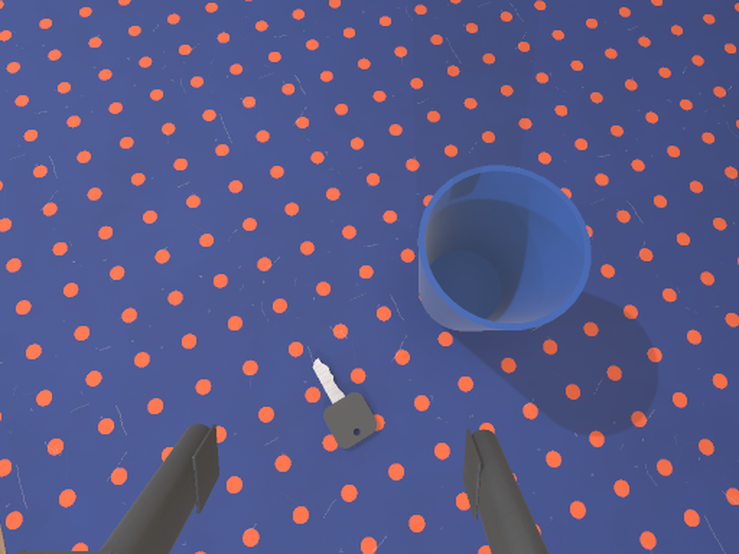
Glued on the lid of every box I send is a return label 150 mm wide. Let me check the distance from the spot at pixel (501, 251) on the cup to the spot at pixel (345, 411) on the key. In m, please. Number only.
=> 0.134
